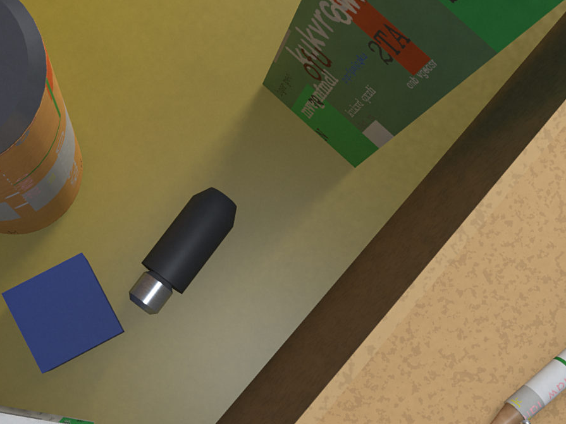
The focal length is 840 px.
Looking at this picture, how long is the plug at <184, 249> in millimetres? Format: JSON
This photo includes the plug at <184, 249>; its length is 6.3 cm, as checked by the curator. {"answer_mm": 63}
